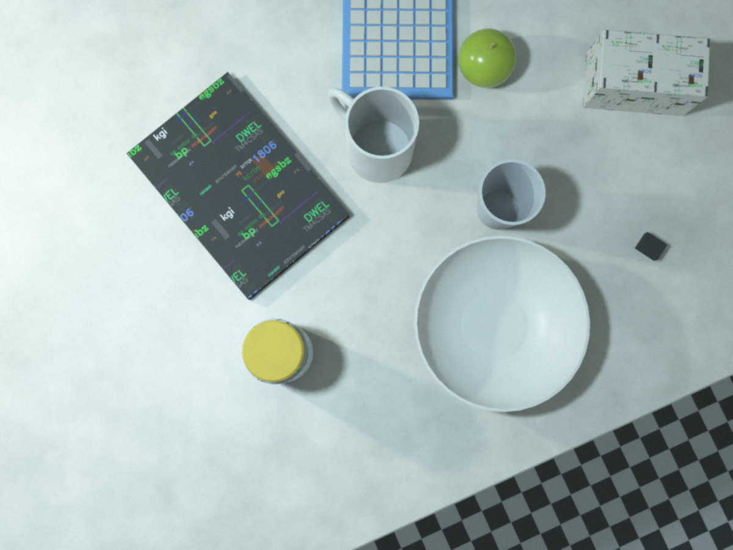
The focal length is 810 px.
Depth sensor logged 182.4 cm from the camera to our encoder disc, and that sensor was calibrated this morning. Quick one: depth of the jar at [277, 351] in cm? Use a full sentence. The z-distance from the camera to the jar at [277, 351] is 80.5 cm.
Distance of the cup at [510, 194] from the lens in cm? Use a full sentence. The range from the camera to the cup at [510, 194] is 93.7 cm.
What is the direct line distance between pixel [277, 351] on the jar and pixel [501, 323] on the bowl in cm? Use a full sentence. In the real scene, pixel [277, 351] on the jar and pixel [501, 323] on the bowl are separated by 26.9 cm, point to point.
